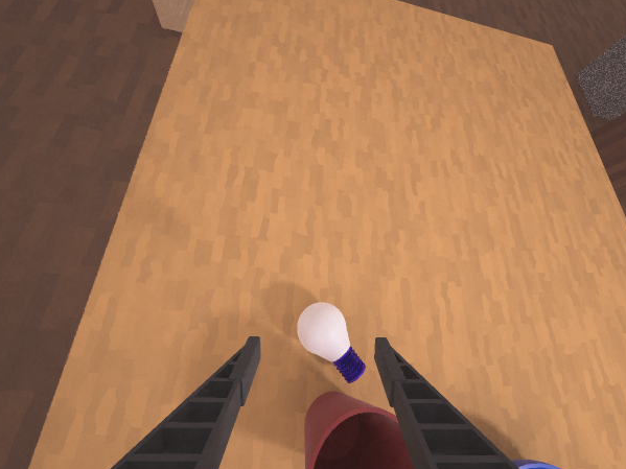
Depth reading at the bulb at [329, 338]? 0.236 metres
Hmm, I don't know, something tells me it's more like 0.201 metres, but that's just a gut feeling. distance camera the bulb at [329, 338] 0.236 metres
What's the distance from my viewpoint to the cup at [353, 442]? 0.252 metres
